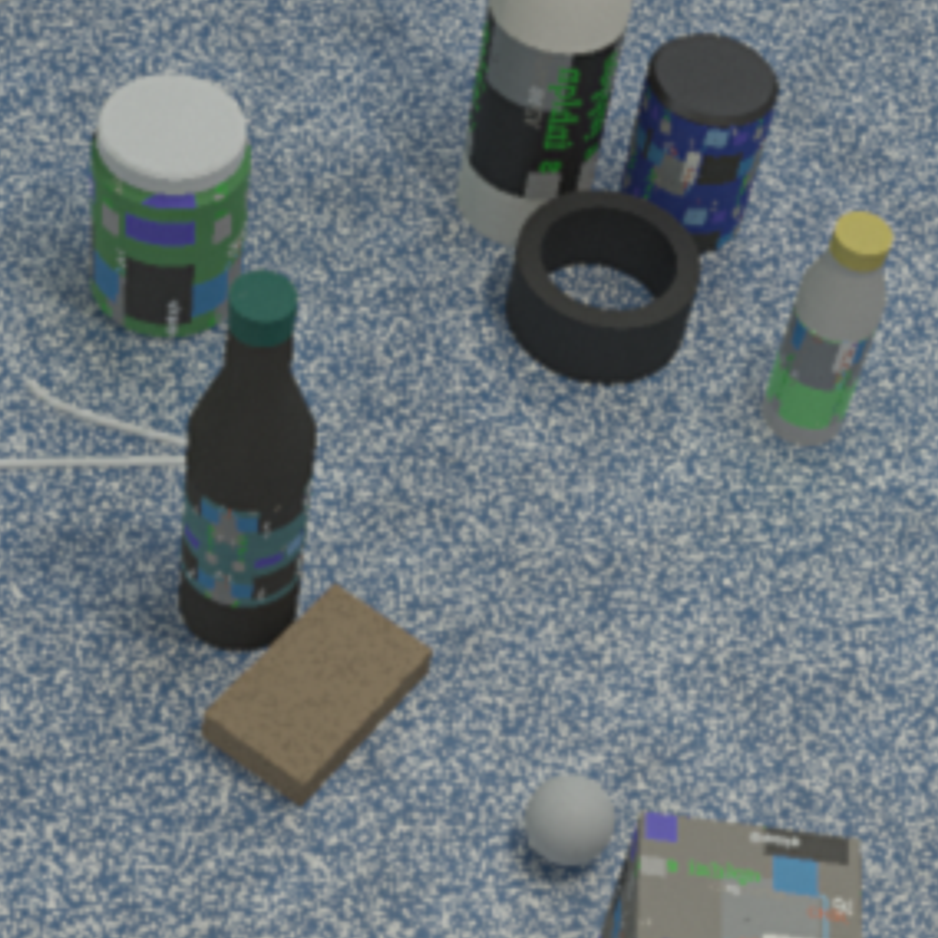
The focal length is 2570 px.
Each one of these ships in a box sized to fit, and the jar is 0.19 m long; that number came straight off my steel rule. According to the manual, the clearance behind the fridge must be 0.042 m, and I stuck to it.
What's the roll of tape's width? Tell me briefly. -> 0.133 m wide.
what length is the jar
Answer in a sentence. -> It's 0.19 m long.
